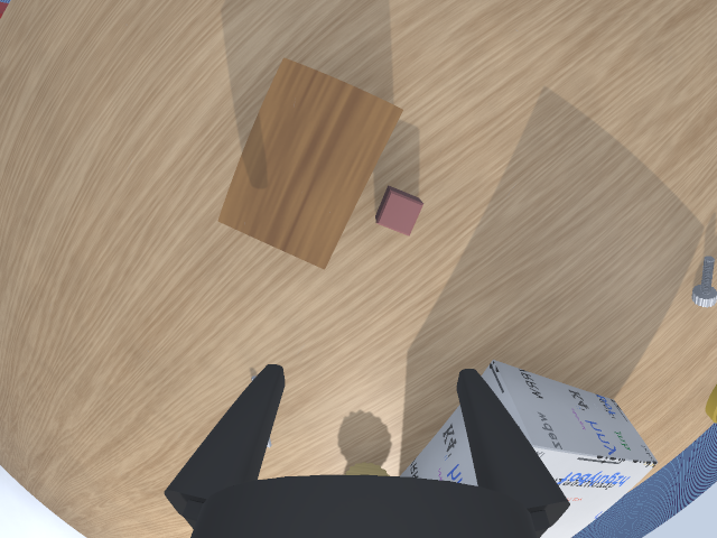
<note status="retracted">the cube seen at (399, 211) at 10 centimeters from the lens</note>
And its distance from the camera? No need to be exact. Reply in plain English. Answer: Measured from the camera, the cube seen at (399, 211) is 17 centimeters away.
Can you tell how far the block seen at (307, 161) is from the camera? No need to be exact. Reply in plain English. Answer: The block seen at (307, 161) has a depth from the camera of 13 centimeters.
